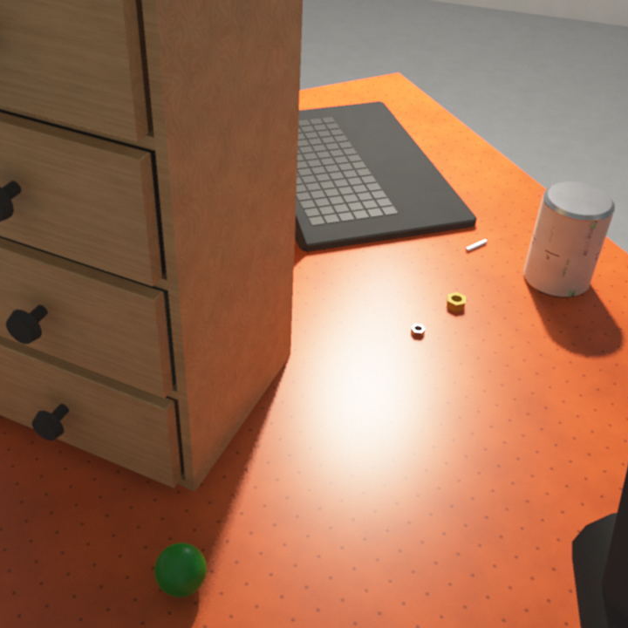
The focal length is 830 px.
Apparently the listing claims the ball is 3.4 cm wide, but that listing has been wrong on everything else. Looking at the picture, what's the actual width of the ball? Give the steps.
Depth ≈ 61.9 cm
Endpoints: (161, 589), (199, 551)
Size in pixels = √((199 - 161)² + (589 - 551)²) = 54 px
True size = depth · size in pixels / focal length = 61.9 · 54 / 830 = 4.0 cm
